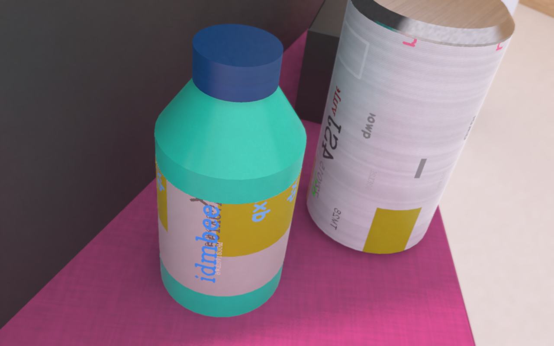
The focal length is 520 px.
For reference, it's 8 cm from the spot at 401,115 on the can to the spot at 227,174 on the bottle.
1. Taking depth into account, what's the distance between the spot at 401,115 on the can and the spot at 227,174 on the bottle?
8 cm
